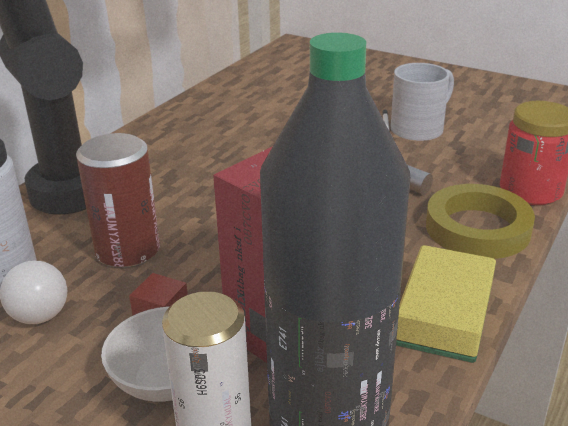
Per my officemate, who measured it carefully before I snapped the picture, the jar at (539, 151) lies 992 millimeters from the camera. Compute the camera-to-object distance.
The stated value is 992 millimeters.
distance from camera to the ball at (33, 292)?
That's 804 millimeters.
